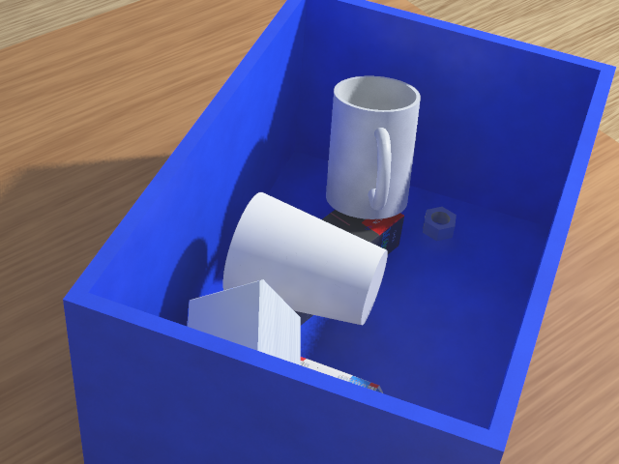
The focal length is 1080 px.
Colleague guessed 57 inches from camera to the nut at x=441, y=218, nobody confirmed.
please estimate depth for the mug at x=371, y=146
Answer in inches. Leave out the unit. 32.4
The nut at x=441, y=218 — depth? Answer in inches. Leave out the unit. 36.4
